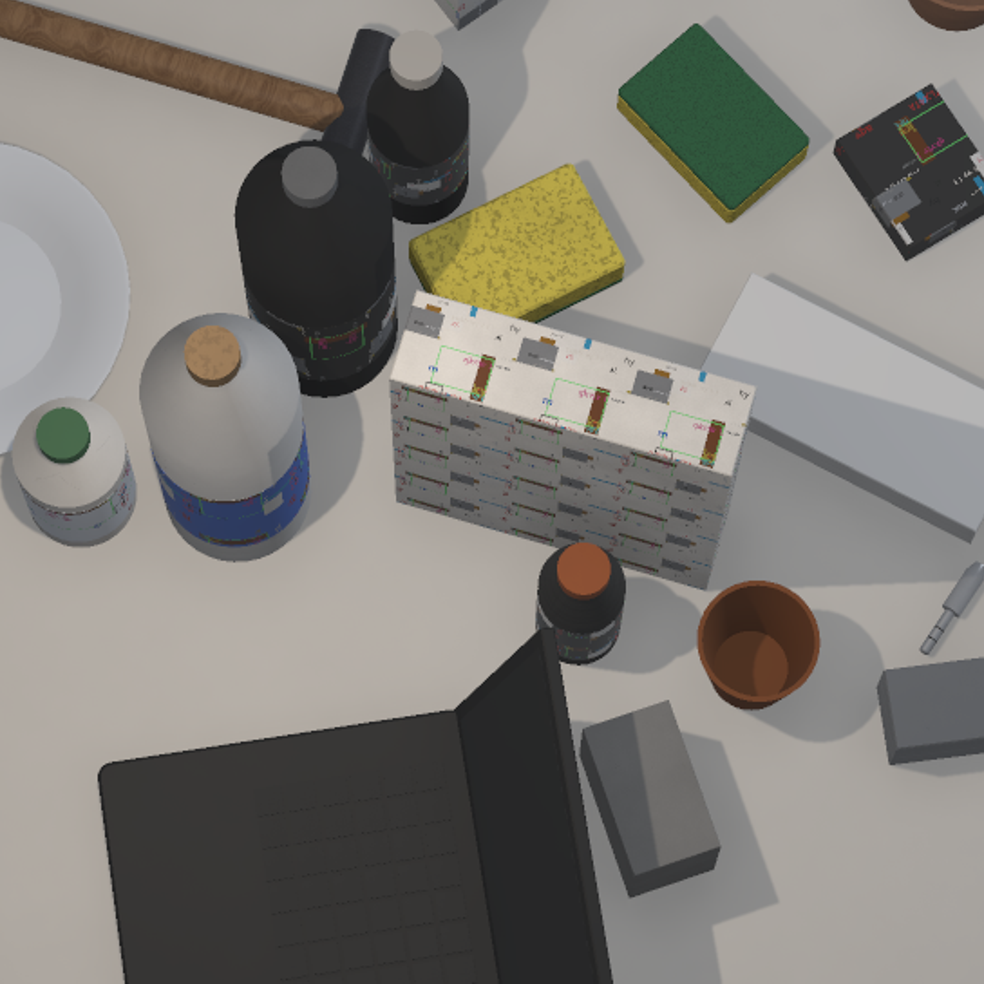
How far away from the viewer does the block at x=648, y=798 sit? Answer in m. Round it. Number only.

2.7

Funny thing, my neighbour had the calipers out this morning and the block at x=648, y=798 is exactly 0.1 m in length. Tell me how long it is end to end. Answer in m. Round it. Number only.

0.1

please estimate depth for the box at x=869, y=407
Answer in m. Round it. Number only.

2.8

